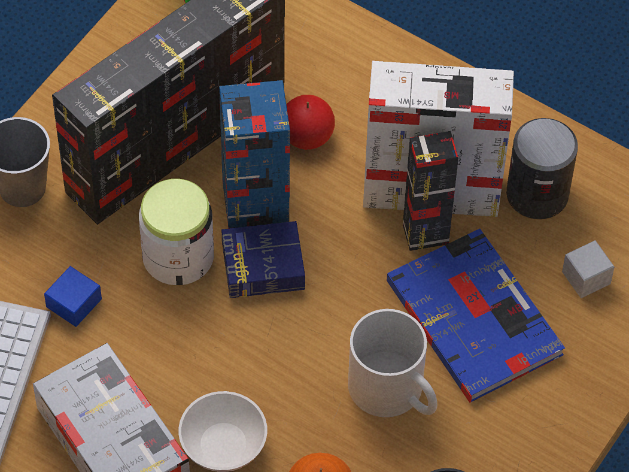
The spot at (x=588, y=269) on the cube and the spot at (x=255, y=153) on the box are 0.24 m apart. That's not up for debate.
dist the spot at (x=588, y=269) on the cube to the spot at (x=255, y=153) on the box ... 0.24 m
